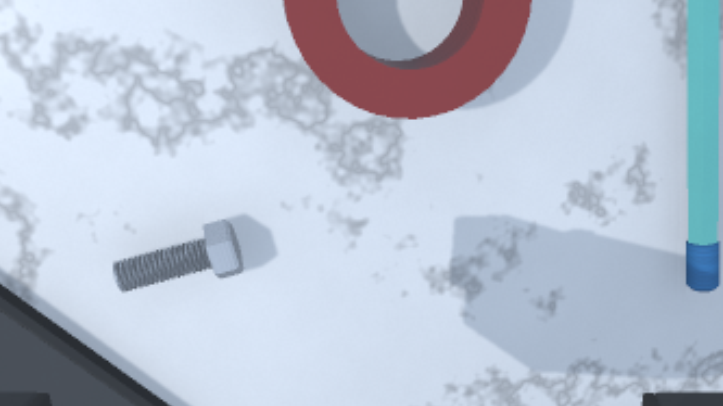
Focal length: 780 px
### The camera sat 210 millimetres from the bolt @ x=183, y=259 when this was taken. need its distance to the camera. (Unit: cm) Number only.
21

